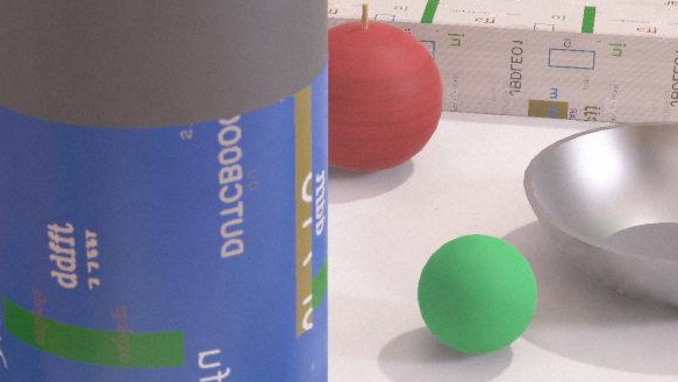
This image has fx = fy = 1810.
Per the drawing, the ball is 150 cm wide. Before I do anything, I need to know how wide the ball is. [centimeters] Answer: 150 cm can't be right. It looks like about 3.9 cm.
